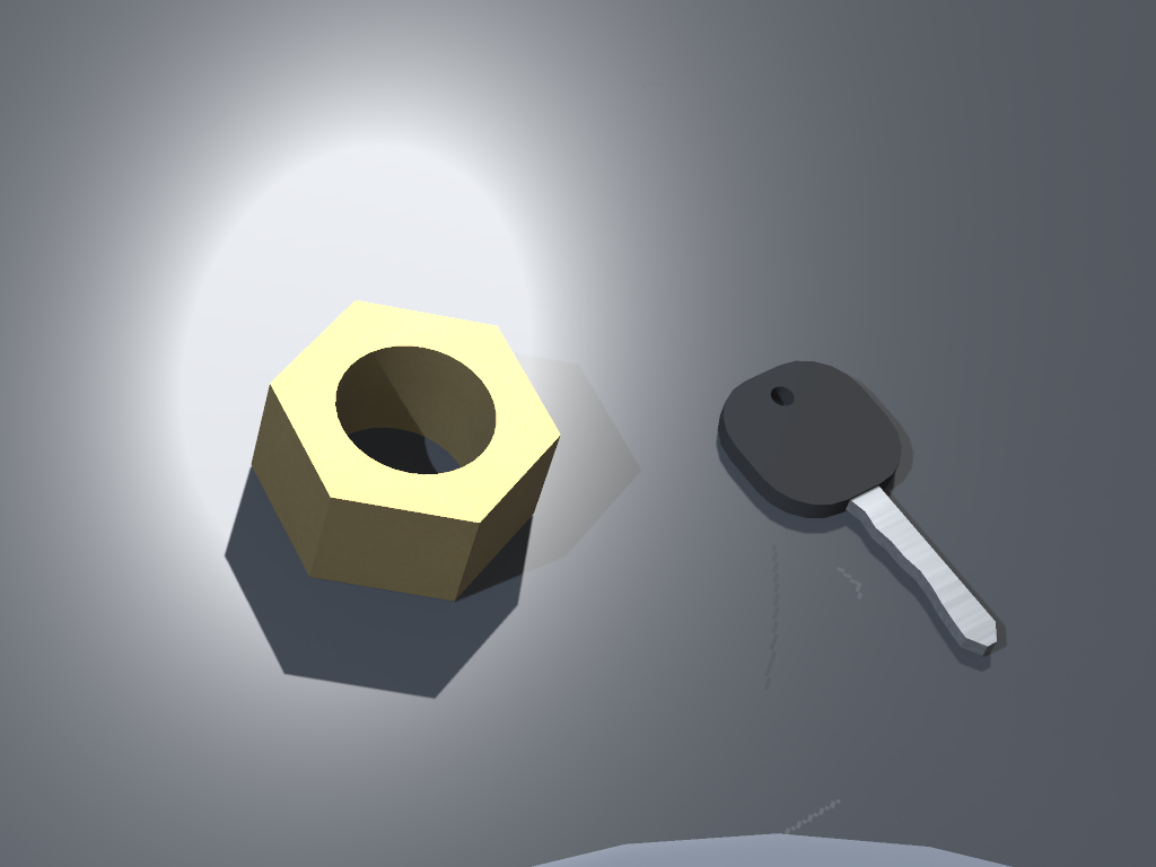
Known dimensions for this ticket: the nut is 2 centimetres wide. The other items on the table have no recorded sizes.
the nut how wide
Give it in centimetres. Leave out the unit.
2

